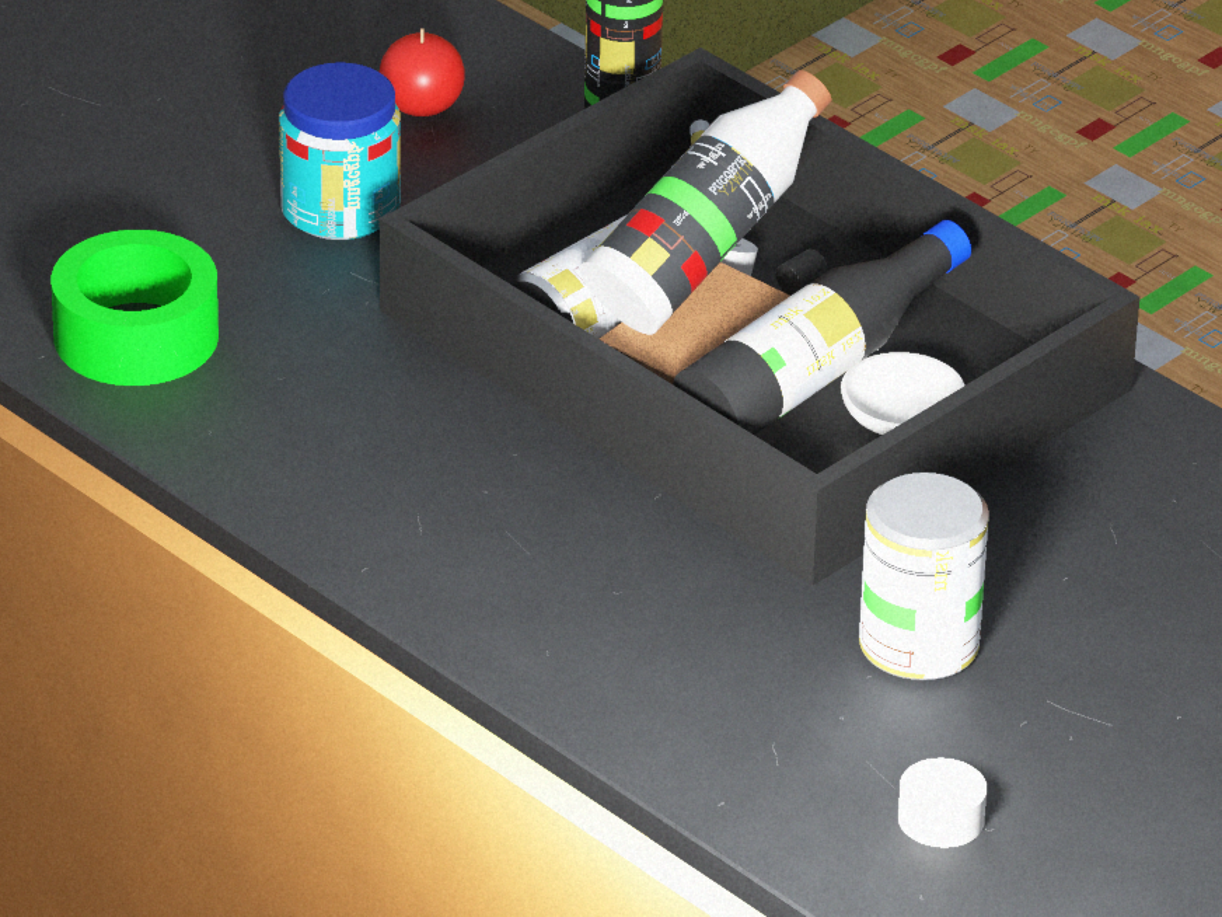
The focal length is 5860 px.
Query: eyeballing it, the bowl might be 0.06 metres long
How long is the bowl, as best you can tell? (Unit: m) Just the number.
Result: 0.07
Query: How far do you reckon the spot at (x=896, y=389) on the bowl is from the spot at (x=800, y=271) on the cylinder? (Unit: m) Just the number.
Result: 0.12
